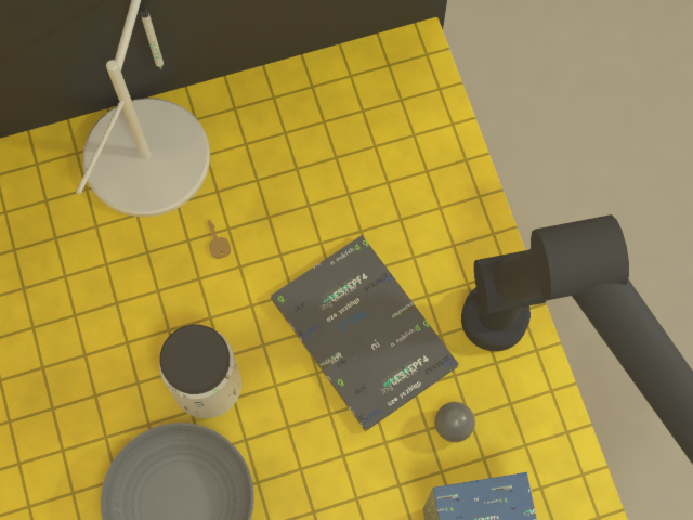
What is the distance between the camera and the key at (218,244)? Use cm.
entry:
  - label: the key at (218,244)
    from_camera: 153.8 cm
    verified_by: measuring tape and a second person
153.8 cm
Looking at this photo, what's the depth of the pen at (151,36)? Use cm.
144.6 cm
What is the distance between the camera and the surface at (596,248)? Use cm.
101.7 cm
